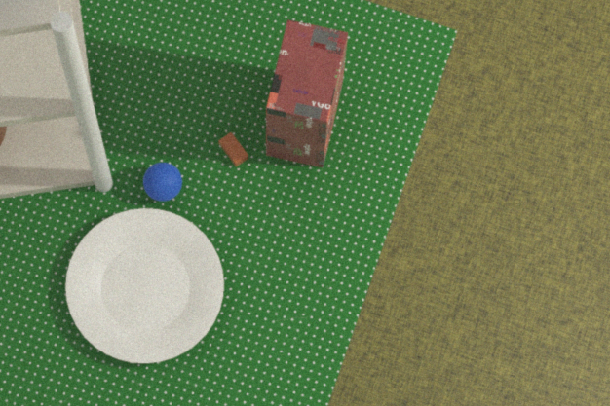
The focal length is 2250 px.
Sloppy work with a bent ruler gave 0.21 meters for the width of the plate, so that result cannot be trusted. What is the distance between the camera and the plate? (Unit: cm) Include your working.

Actual size ~ 17.0 cm
Opposite edges: (89, 341), (199, 231)
Size in the image = sqrt((199 - 89)**2 + (341 - 231)**2) = 156 px
Depth = focal length * actual size / size in the image = 2250 * 17.0 / 156 = 245.2 cm
